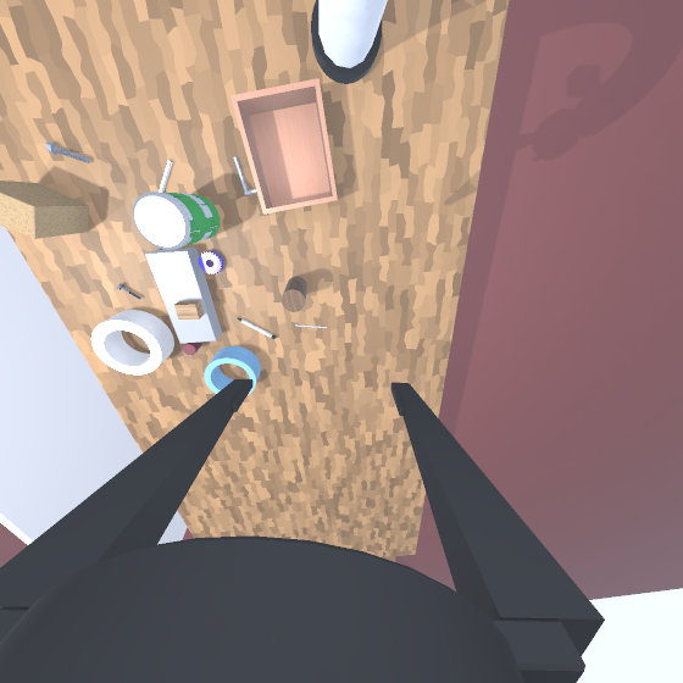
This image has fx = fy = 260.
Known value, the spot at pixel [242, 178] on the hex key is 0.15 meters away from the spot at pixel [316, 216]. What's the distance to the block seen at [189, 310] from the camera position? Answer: 0.53 meters
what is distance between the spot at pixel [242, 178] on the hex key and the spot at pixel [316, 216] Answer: 0.15 meters
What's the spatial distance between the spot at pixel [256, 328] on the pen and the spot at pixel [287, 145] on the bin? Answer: 0.37 meters
